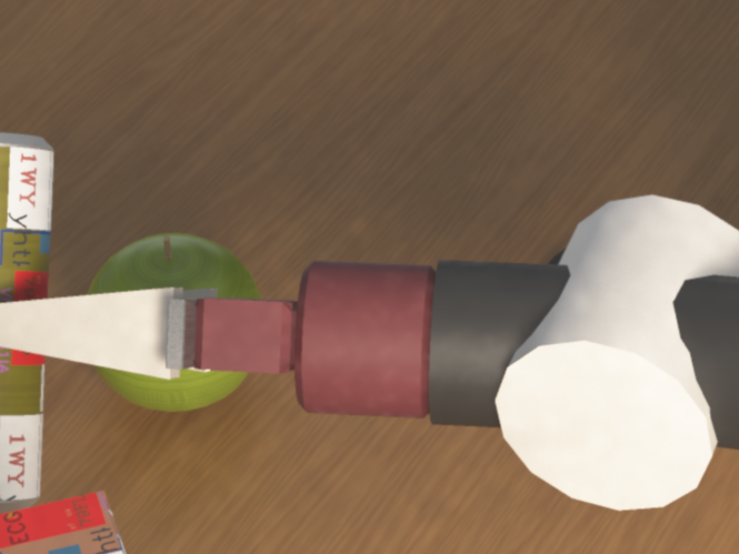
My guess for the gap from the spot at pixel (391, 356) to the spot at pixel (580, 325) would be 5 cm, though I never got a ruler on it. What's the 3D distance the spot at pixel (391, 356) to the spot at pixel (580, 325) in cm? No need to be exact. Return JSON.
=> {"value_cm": 7}
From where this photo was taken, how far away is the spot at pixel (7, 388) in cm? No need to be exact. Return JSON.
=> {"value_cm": 83}
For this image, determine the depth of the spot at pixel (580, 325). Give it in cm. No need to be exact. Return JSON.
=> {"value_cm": 78}
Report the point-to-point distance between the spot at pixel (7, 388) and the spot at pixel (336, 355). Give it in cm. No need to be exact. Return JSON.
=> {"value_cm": 12}
